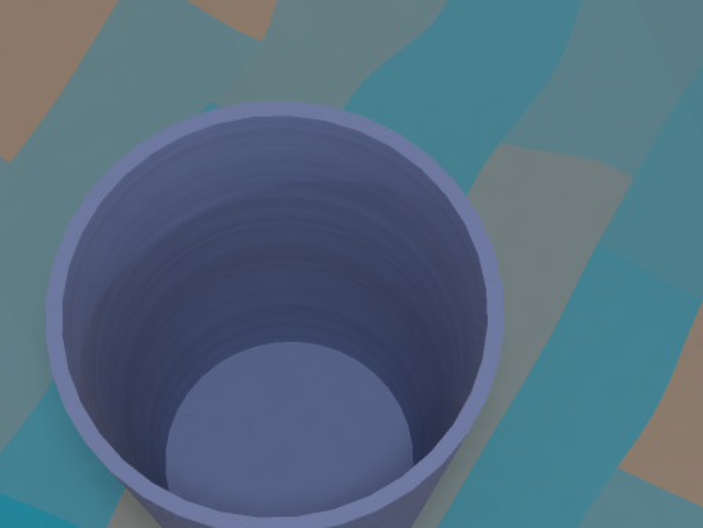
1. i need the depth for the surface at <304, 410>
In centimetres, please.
62.2
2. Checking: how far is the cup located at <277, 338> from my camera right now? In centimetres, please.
62.6
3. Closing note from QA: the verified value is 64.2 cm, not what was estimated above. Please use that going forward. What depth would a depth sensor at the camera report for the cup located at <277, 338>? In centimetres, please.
64.2
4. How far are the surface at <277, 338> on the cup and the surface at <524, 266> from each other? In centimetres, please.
5.8
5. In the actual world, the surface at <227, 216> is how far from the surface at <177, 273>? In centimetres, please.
1.7
